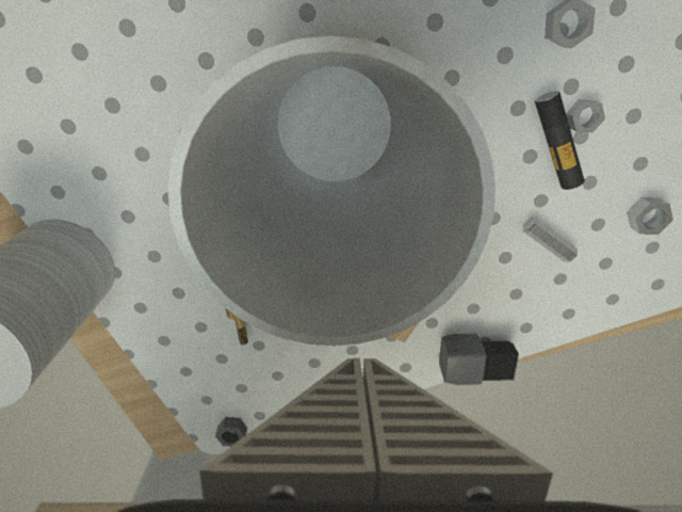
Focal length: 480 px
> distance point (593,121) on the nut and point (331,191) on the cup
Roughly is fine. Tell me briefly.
Close to 12 cm.
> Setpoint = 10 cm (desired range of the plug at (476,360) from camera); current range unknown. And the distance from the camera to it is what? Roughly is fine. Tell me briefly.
Depth: 25 cm.
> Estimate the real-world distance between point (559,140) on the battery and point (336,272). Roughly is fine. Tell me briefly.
About 12 cm apart.
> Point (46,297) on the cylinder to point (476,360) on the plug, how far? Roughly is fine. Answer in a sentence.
My estimate is 20 cm.
